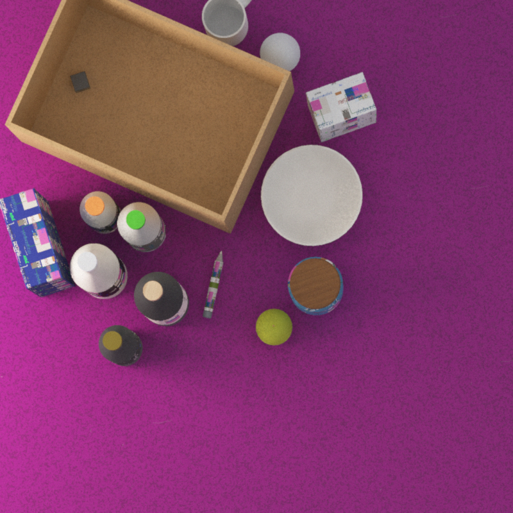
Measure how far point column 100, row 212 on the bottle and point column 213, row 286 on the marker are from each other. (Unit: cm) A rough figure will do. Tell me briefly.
Around 26 centimetres, point to point.
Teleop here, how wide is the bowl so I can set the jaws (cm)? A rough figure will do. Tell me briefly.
17 centimetres, roughly.
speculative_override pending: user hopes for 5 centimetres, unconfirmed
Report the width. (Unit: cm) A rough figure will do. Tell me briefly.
Just about 17 centimetres.
